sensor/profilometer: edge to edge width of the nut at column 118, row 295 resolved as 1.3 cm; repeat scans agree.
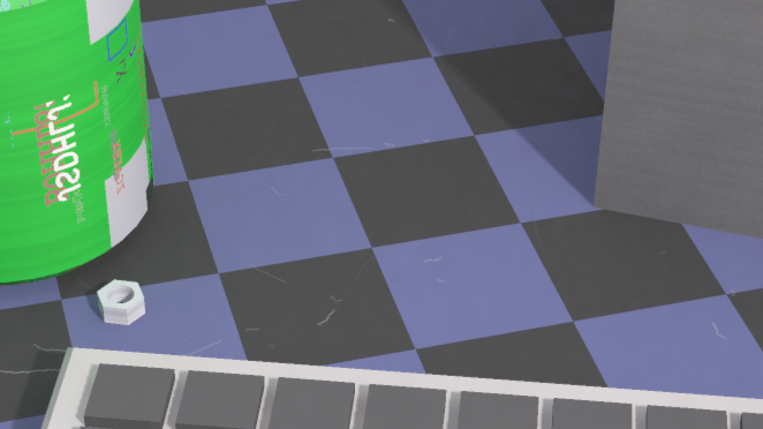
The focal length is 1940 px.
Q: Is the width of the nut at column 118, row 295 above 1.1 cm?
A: yes
